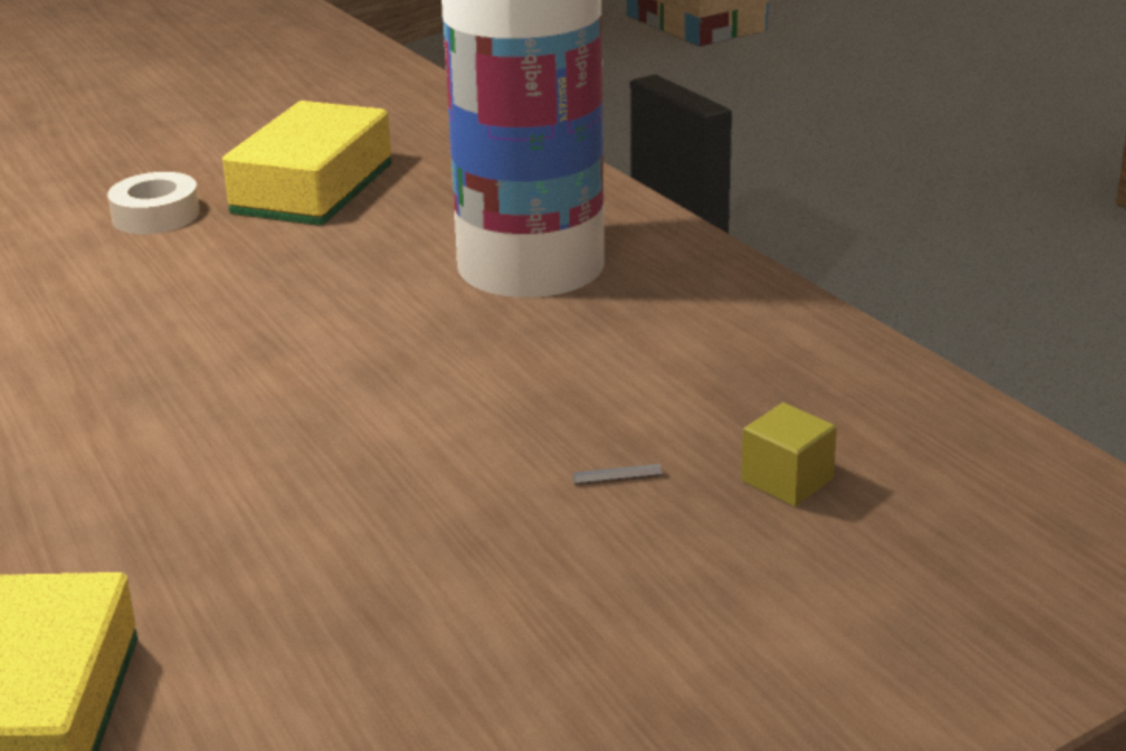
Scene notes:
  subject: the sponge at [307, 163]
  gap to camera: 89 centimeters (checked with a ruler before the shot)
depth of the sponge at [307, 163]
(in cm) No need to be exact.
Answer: 89 centimeters
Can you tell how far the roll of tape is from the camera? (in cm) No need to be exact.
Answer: 90 centimeters
